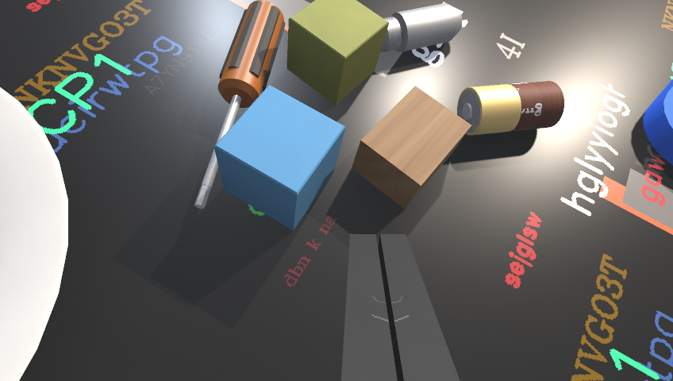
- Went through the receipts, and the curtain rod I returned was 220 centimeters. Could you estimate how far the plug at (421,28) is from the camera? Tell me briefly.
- It's 24.6 centimeters away.
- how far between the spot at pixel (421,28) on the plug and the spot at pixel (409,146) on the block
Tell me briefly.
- About 8.9 centimeters, straight-line.
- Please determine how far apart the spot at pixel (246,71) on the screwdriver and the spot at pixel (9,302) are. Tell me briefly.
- Just about 13.8 centimeters.
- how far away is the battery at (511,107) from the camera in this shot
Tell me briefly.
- About 22.1 centimeters from the camera.
